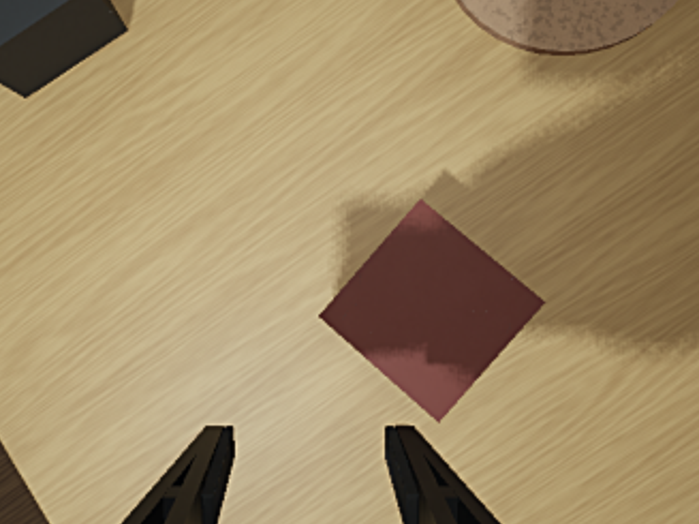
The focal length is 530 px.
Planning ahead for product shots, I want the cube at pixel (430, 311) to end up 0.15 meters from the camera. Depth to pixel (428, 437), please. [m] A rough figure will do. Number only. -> 0.2
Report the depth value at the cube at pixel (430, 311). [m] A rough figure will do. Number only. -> 0.16
